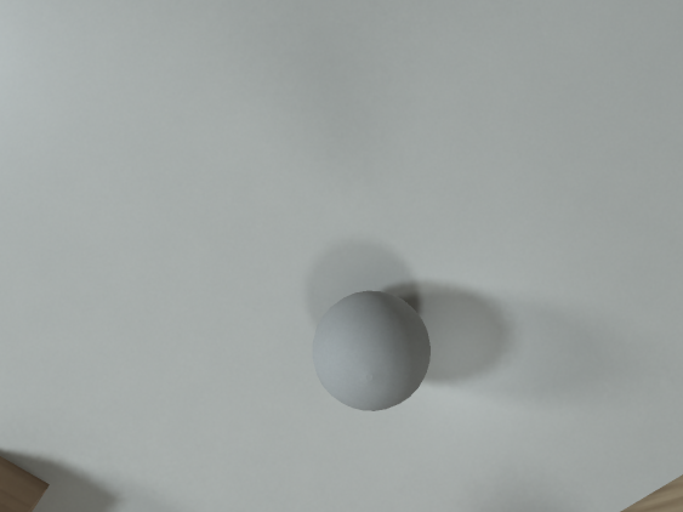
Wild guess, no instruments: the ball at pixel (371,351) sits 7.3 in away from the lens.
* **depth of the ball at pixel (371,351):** 8.5 in.
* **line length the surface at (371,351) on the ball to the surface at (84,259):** 4.8 in.
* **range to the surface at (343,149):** 9.4 in.
